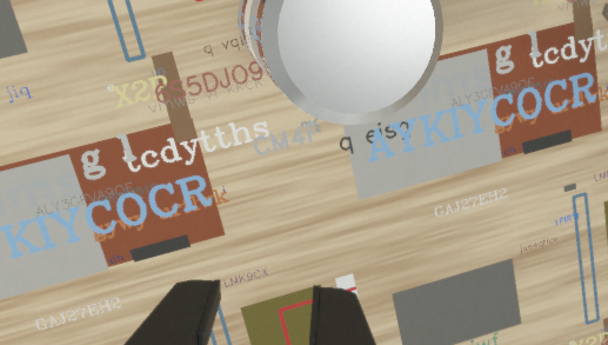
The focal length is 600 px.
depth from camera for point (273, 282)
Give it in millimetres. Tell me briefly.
Measured from the camera, point (273, 282) is 330 mm away.
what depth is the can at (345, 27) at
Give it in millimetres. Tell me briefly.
The z-distance from the camera to the can at (345, 27) is 165 mm.
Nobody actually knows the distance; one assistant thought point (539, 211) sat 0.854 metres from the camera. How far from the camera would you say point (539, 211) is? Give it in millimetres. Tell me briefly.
The range from the camera to point (539, 211) is 344 mm.
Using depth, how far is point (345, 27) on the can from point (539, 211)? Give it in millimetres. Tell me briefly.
From point (345, 27) on the can to point (539, 211) it is 227 mm.
